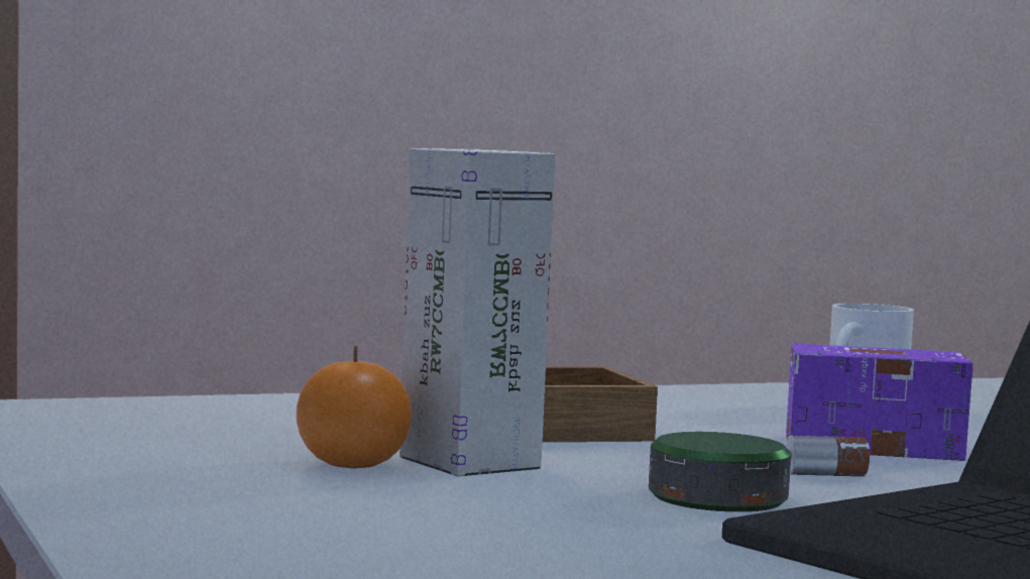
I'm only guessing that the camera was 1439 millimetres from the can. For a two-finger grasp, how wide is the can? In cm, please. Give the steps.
Depth ≈ 104.6 cm
Endpoints: (650, 467), (789, 475)
Span in pixels = √((789 − 650)² + (475 − 467)²) = 139 px
Focal length ≈ 1740 px
Real span = depth × span in pixels / focal length = 104.6 × 139 / 1740 = 8.4 cm
